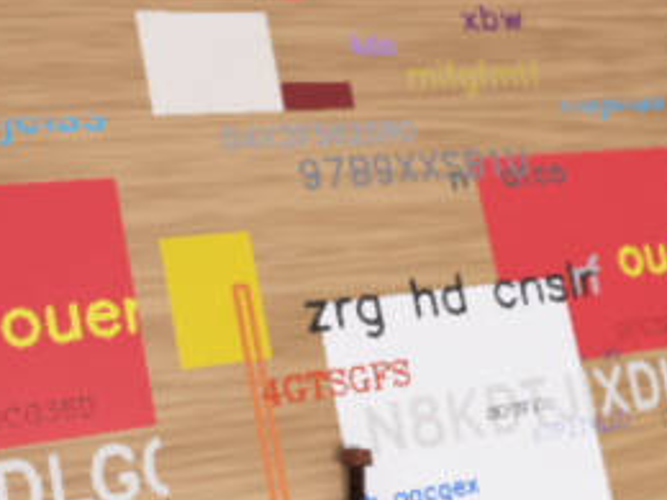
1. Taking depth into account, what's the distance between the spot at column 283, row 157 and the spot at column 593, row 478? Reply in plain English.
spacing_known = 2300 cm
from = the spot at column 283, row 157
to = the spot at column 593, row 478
That 2300 cm doesn't fit this picture. I'd estimate 15.1 cm.
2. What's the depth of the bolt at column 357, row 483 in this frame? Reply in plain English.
The bolt at column 357, row 483 sits about 30.6 cm away.
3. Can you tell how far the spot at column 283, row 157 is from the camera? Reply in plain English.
It's 33.6 cm away.
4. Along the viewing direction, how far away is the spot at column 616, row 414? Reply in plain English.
35.9 cm, roughly.
